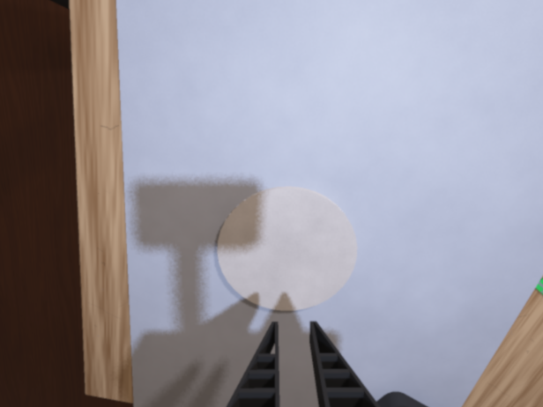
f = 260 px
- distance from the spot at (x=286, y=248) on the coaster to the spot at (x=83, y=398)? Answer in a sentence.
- It comes to 2102 millimetres.
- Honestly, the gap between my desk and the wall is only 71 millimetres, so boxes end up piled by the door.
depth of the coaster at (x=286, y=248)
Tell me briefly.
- Maybe 183 millimetres.
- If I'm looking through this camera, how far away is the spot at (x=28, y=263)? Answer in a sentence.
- It's roughly 1218 millimetres from the lens.
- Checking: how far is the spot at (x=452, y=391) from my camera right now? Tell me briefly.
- 230 millimetres, roughly.
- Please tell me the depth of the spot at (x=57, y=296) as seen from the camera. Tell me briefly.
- Roughly 1277 millimetres.
